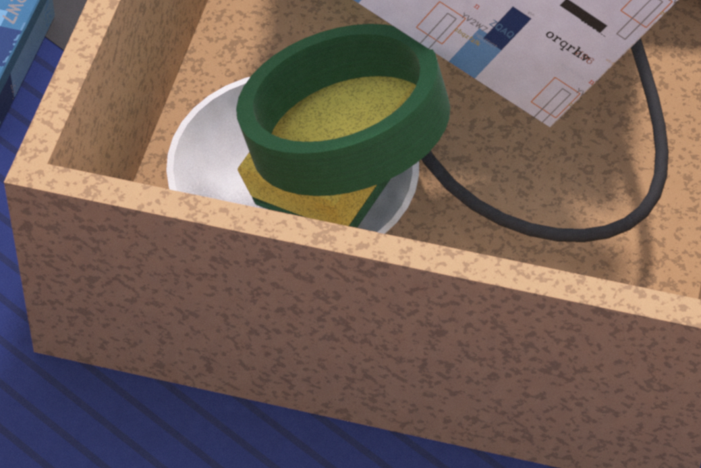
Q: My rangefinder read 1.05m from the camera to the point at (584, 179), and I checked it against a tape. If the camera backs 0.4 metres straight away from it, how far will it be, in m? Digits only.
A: 1.45
